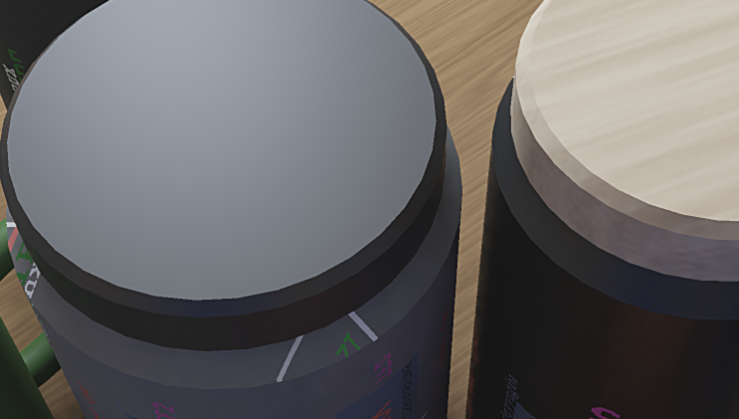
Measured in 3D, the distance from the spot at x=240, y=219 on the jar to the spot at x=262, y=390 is 3 centimetres.
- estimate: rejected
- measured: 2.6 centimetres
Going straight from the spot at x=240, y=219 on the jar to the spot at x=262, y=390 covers 2.6 centimetres.
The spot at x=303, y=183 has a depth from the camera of 17.8 centimetres.
